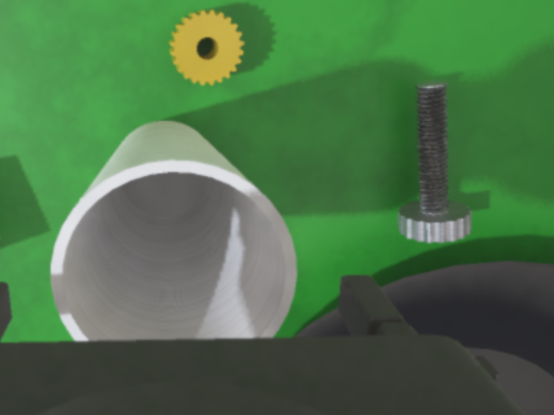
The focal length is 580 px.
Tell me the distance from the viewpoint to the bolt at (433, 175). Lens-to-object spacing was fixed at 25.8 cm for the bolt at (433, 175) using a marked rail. 25.8 cm
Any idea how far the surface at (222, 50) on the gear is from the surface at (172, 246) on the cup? 8 cm
